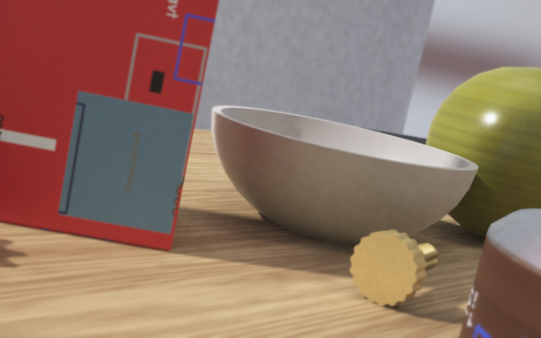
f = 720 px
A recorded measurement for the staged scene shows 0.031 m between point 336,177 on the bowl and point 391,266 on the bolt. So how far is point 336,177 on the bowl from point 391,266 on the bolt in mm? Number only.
31

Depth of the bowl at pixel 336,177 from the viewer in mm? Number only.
172

